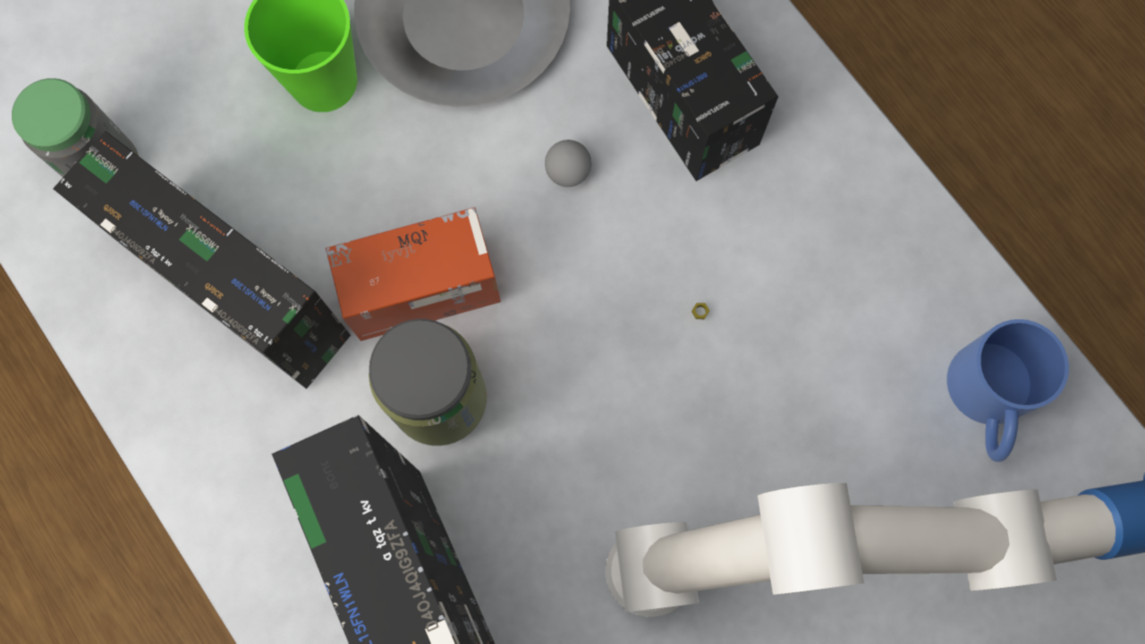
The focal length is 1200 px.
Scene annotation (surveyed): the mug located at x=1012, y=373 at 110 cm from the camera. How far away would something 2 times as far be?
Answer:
220 cm
